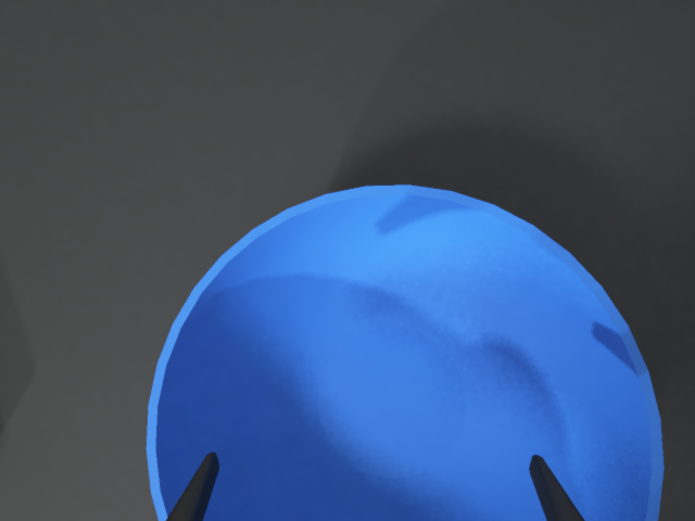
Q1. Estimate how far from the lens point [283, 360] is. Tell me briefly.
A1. Estimated at 18.1 centimeters.

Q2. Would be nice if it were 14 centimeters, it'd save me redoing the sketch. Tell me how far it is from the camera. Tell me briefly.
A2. Around 18.1 centimeters.

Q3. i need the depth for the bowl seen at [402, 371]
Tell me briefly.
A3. Close to 18 centimeters.

